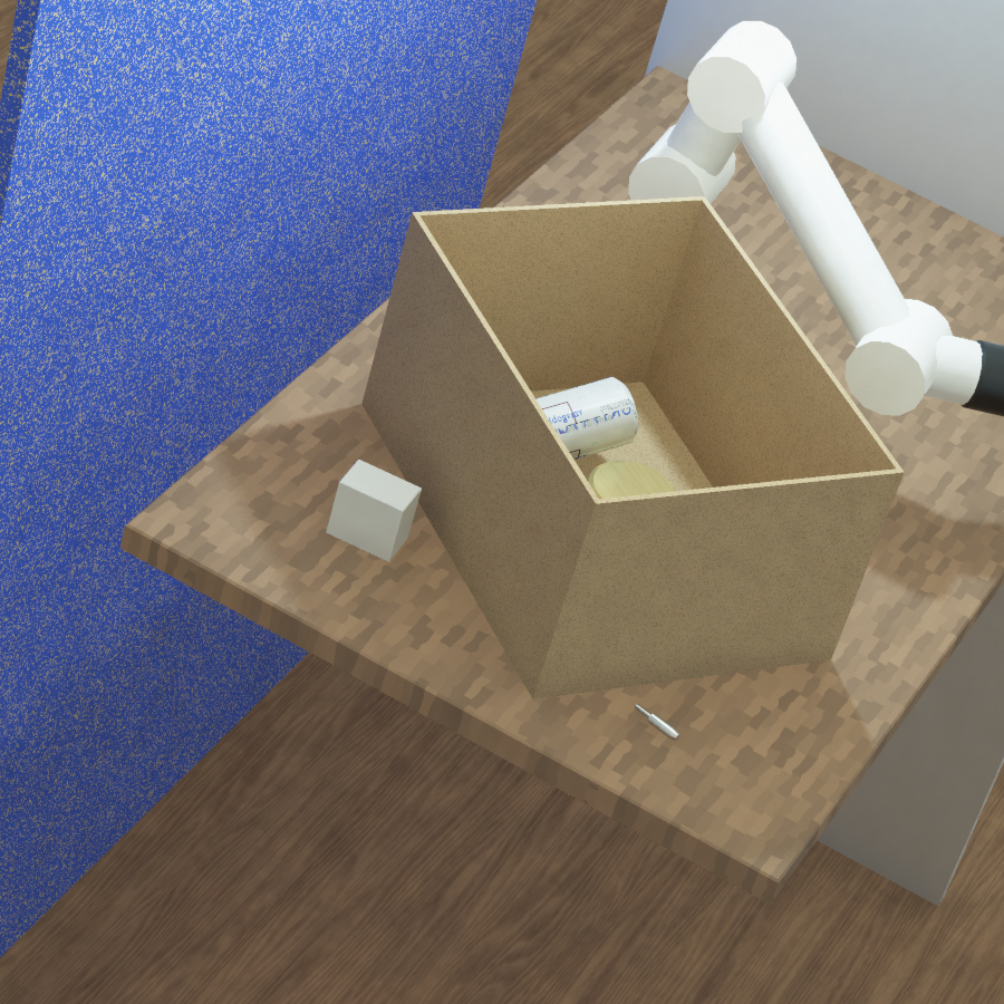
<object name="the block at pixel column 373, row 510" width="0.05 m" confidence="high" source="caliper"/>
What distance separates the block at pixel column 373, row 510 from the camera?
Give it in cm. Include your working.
Actual size = 5.0 cm (given)
Edge pixels: (335, 493), (409, 527)
Apparent size = √((409 − 335)² + (527 − 493)²) = 81 px
Focal length ≈ 3460 px
Distance = focal length × actual size / apparent size = 3460 × 5.0 / 81 = 213.6 cm
